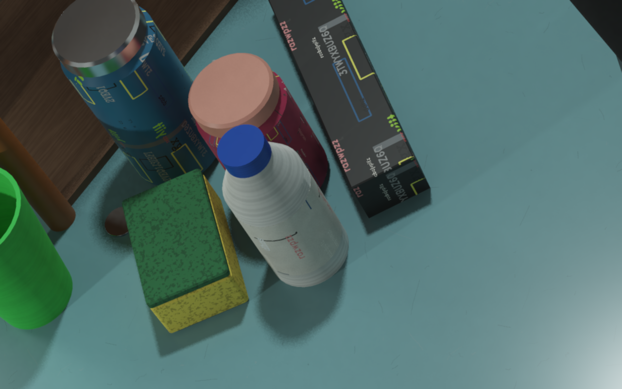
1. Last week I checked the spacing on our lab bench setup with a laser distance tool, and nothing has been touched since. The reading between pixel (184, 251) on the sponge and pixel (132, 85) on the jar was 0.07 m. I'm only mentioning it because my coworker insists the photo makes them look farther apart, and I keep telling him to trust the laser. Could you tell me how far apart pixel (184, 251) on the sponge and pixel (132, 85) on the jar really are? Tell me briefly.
Between pixel (184, 251) on the sponge and pixel (132, 85) on the jar, the distance is 0.07 m.
